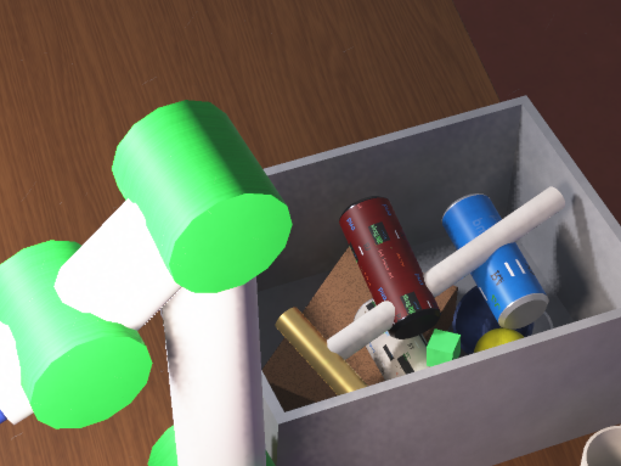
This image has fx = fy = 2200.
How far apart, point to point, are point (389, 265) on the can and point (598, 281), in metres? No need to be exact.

0.2

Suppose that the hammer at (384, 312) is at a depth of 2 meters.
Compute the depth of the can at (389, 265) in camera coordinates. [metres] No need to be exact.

2

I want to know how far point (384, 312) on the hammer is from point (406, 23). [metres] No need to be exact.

0.6

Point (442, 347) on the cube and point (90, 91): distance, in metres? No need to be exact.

0.6

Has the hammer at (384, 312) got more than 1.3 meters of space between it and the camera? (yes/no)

yes

